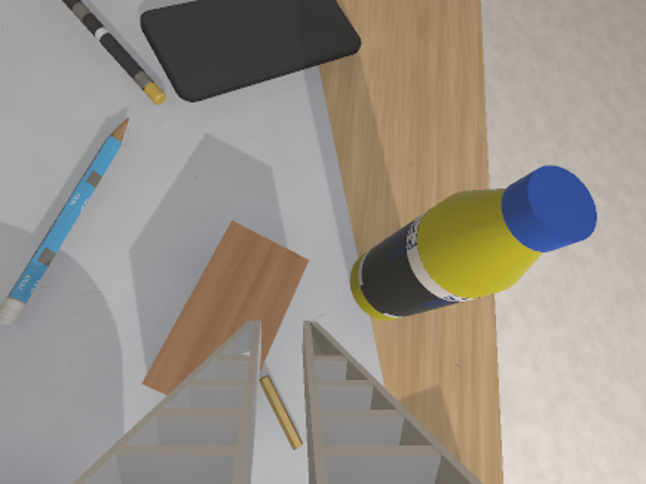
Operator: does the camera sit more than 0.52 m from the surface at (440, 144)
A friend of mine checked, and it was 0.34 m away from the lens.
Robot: No.
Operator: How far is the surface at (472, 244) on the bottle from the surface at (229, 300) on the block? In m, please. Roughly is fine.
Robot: ~0.12 m.
